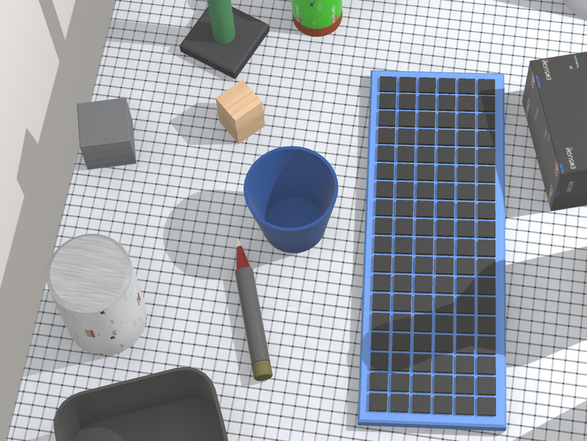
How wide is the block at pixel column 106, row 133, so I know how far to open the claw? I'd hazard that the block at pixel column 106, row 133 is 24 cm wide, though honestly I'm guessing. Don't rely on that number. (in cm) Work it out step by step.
Depth ~ 143.6 cm
Edges: (79, 137), (133, 130)
Size in the image = sqrt((133 - 79)**2 + (137 - 130)**2) = 54 px
Focal length ~ 1530 px
Physical size = depth * size in the image / focal length = 143.6 * 54 / 1530 = 5.1 cm
